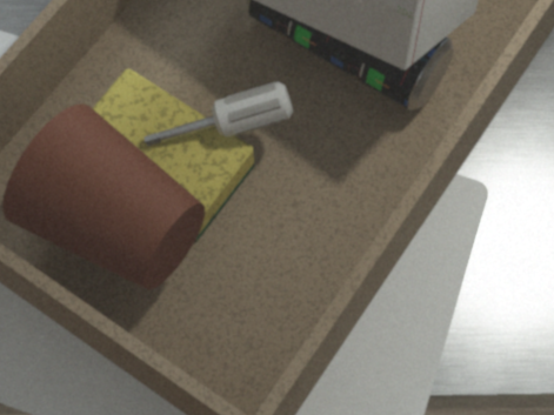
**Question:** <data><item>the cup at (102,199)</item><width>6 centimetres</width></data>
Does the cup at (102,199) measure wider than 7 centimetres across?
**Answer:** no

